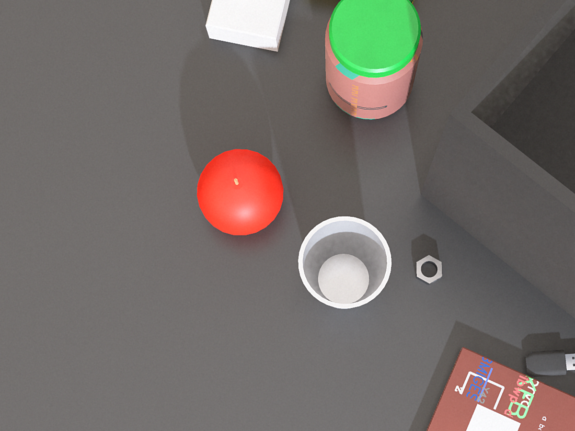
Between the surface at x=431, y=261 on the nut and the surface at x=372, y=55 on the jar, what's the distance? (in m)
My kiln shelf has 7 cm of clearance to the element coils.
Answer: 0.174 m
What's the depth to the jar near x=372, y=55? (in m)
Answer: 0.766 m
